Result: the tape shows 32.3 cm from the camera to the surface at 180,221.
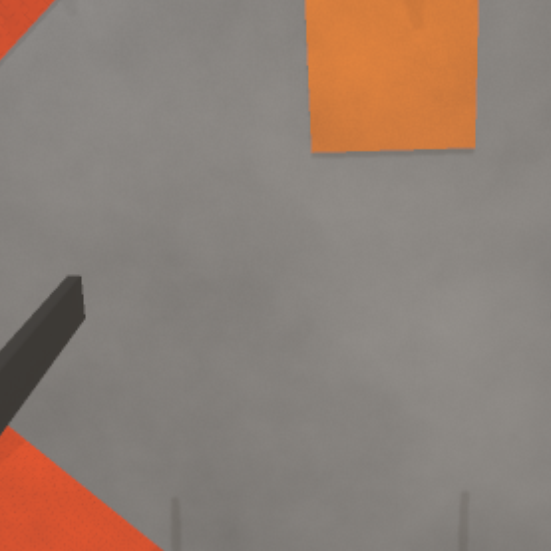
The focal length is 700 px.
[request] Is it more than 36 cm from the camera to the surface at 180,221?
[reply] No.
